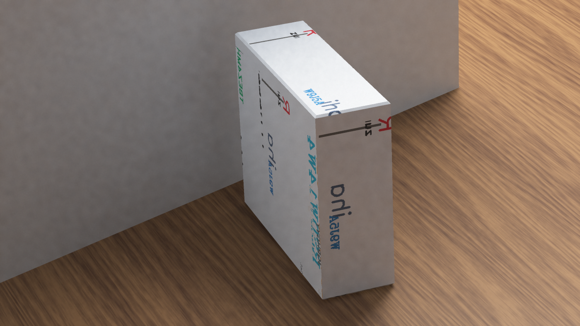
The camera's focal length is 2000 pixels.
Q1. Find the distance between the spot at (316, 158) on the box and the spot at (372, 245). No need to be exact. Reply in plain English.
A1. Around 4 cm.

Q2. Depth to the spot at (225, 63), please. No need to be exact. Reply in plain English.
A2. Estimated at 77 cm.

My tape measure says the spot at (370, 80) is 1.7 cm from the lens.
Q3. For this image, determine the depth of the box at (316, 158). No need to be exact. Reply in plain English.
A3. The depth is 68 cm.

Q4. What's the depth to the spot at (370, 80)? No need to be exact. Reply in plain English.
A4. I think there's been a mix-up: it looks like 83 cm, not 1.7 cm.

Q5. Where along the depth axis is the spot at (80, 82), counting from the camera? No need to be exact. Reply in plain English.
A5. The depth is 73 cm.

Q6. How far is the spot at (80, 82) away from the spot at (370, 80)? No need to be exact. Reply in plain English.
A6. Approximately 15 cm.

